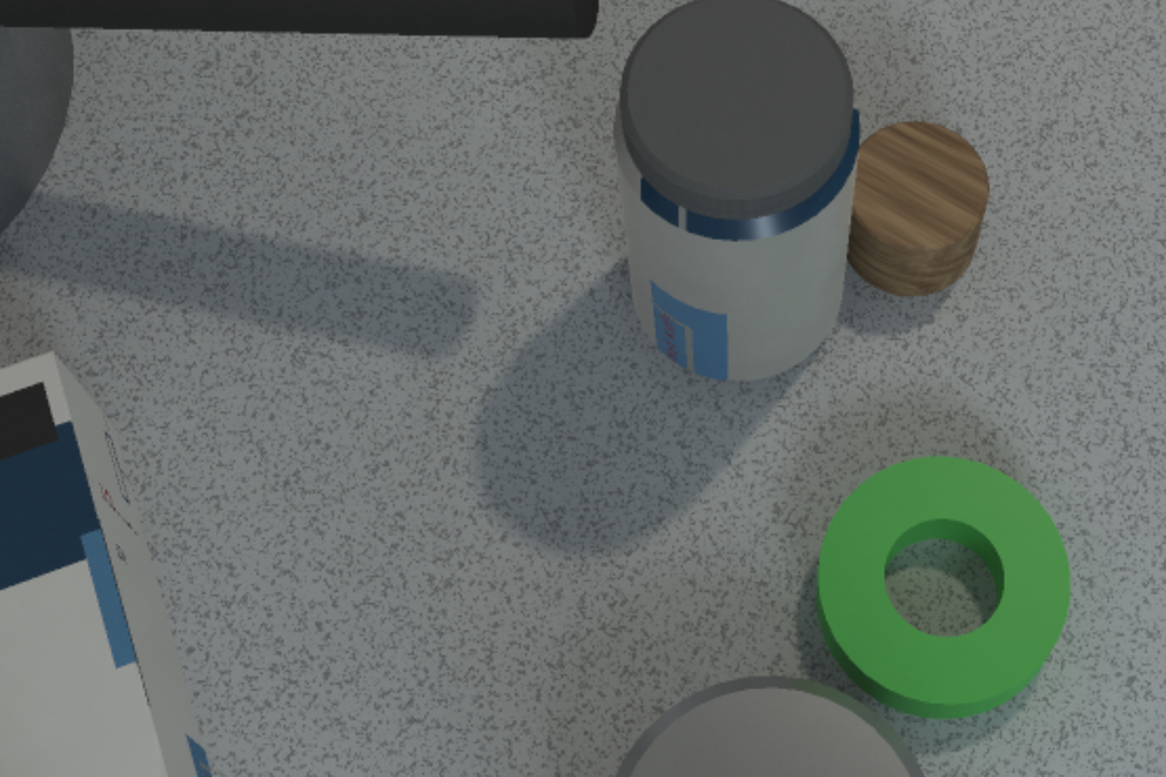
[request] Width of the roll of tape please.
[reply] I'd estimate 66 mm.
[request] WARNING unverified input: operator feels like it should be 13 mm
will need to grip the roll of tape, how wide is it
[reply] Looks like 66 mm.
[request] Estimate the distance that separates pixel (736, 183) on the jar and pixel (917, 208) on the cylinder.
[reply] About 108 mm, straight-line.
